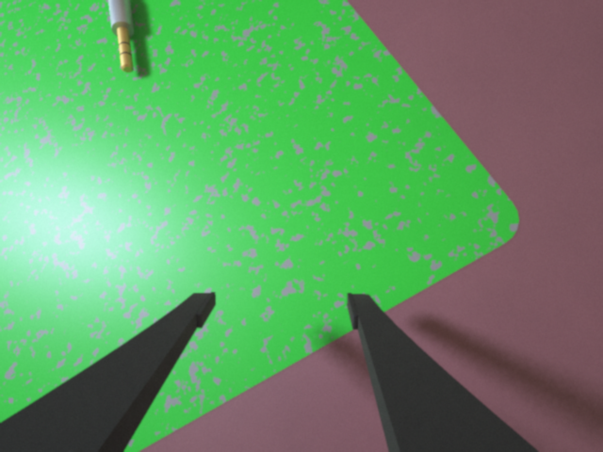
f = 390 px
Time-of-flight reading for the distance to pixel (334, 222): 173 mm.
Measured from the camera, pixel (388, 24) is 193 mm away.
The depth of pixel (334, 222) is 173 mm.
